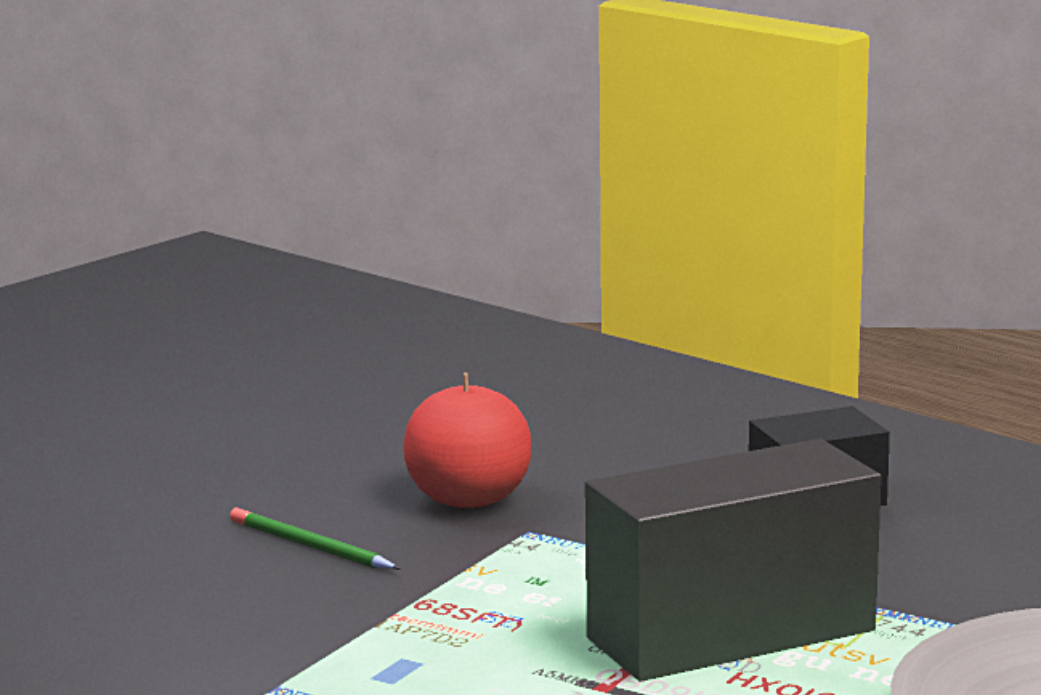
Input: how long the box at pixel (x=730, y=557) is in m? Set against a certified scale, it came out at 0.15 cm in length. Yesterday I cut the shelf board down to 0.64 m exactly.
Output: Roughly 0.15 m. The 0.15 cm figure must have the wrong number or unit.
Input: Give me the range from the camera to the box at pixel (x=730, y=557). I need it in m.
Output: roughly 1.3 m
